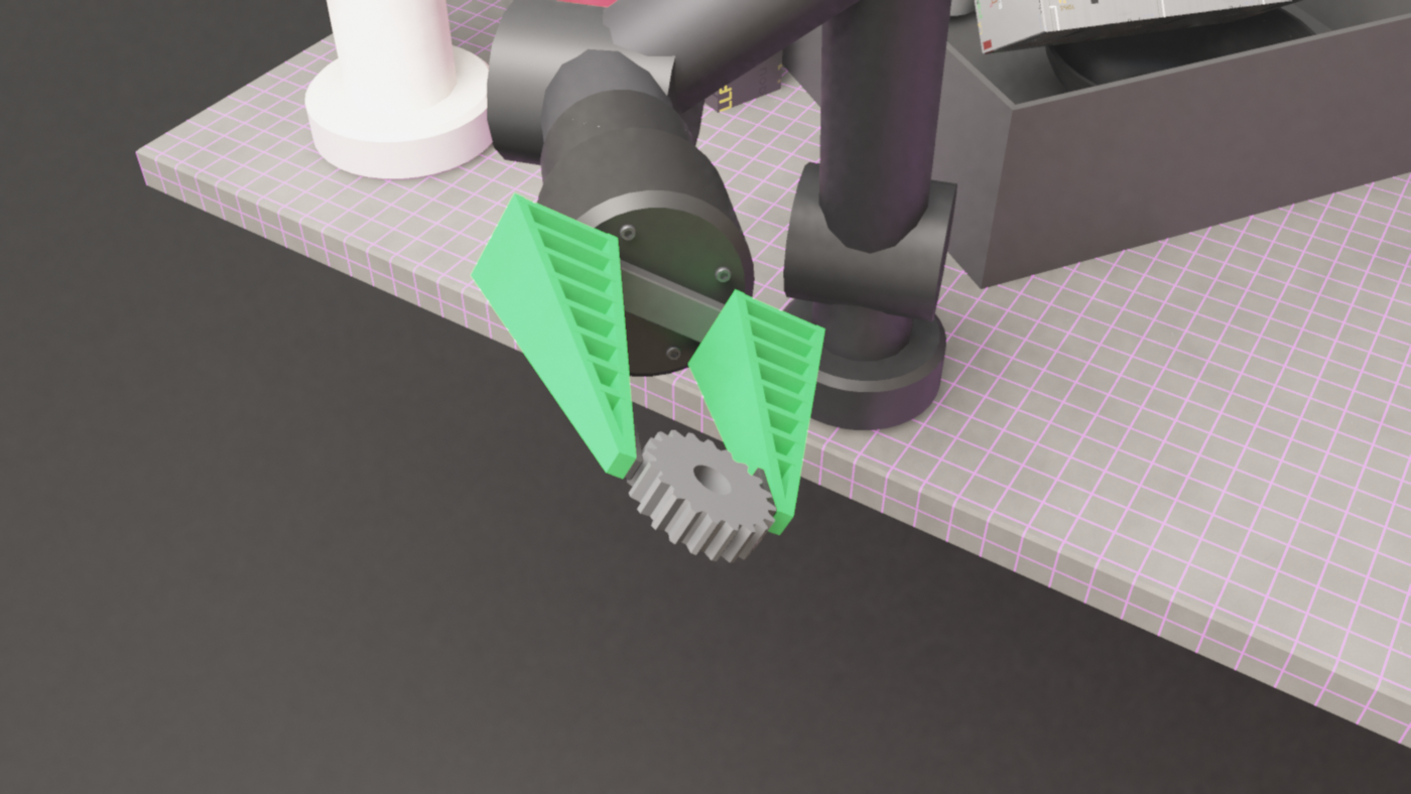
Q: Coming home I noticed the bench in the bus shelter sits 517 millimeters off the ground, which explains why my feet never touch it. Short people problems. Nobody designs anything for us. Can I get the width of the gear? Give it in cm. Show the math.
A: Distance: about 33.8 cm
Edges: (643, 458), (762, 537)
Span in the image = sqrt((762 - 643)^2 + (537 - 458)^2) = 143 px
Focal length: about 1380 px
Physical span = distance * span in the image / focal length = 33.8 * 143 / 1380 = 3.5 cm
